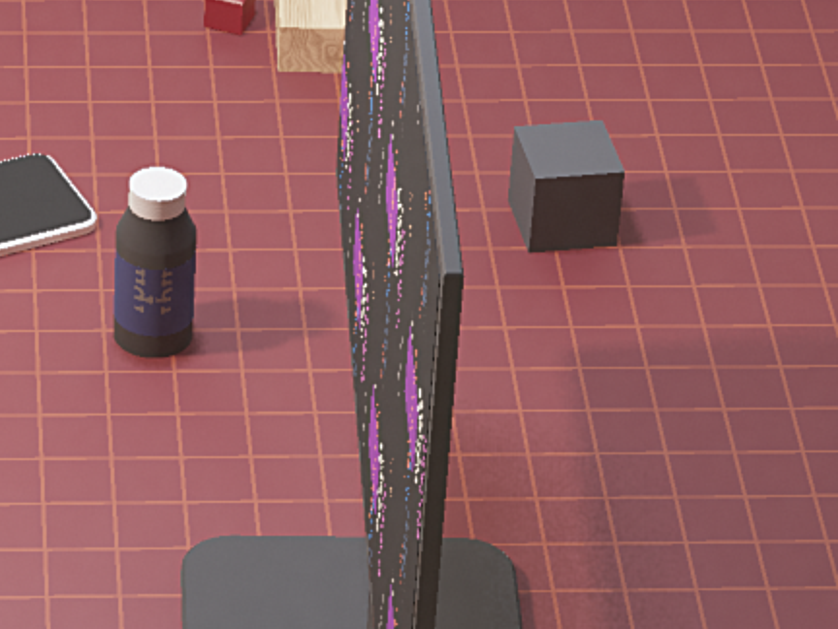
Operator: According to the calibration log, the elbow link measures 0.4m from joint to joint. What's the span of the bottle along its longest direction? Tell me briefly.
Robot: I'd put the bottle at 0.11m.
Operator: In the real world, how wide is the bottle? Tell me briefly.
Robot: The bottle: about 0.04m.
